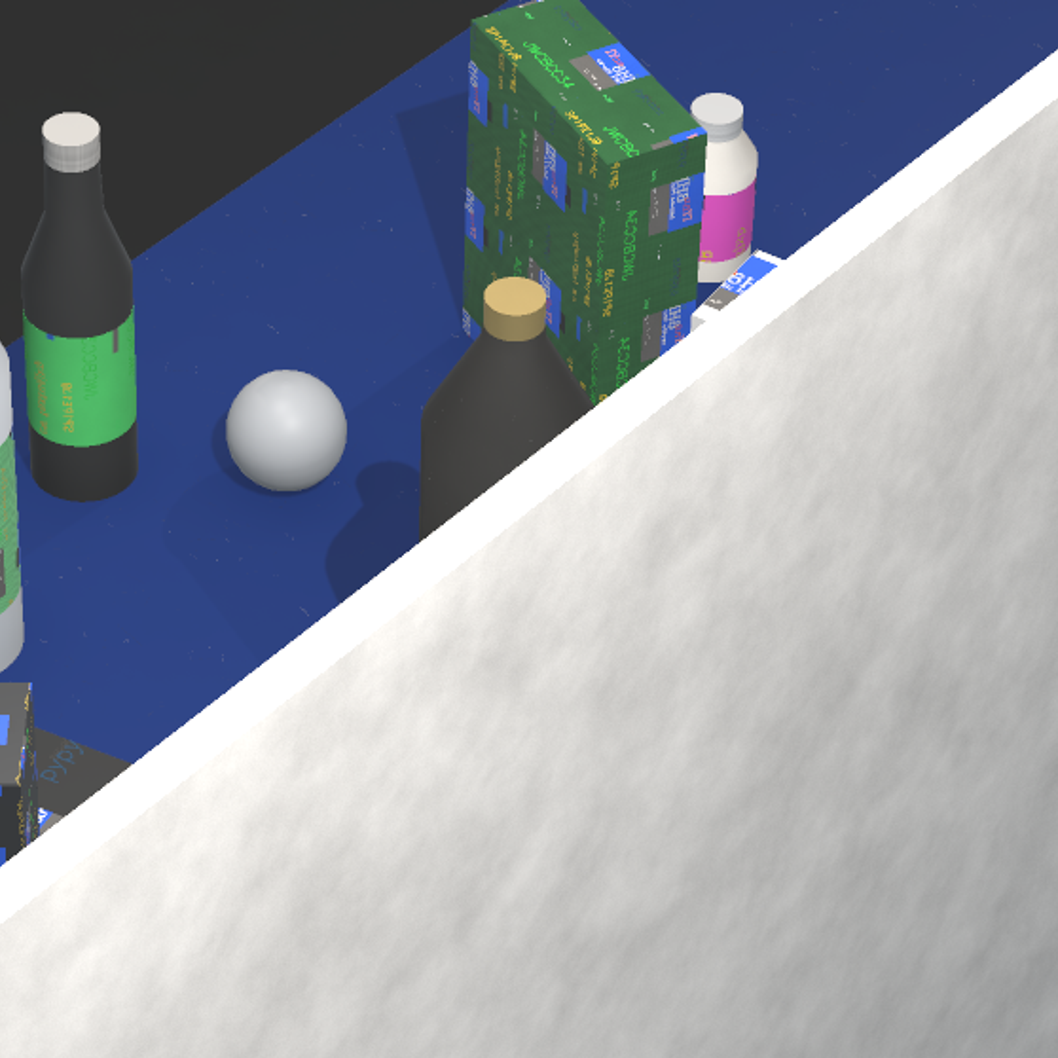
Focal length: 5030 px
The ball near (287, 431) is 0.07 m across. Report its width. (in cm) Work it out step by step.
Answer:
Real size = 7.0 cm (given)
So the width is 7.0 cm.
